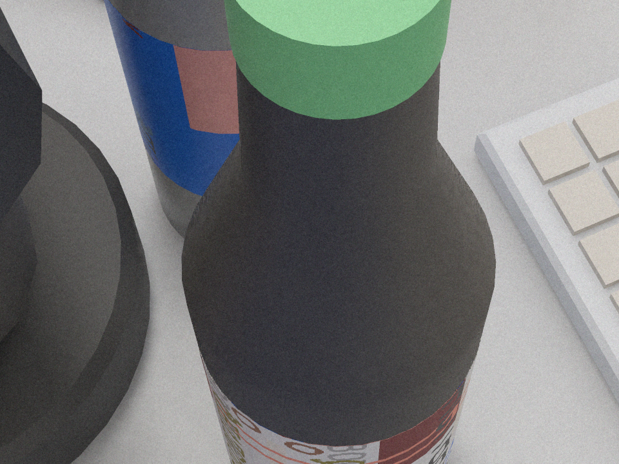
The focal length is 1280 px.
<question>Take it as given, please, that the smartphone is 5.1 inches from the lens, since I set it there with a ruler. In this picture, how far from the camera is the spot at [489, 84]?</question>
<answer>~16.6 inches</answer>
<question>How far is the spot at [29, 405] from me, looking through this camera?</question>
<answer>~13.4 inches</answer>
